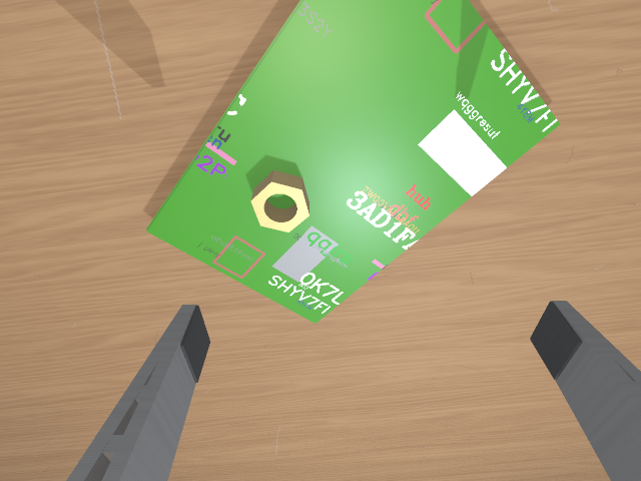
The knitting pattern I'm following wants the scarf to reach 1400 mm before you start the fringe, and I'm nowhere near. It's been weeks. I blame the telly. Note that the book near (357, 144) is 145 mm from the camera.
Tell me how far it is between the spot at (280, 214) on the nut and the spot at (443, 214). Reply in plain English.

It comes to 78 mm.

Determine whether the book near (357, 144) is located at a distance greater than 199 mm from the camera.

no

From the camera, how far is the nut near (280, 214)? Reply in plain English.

158 mm.

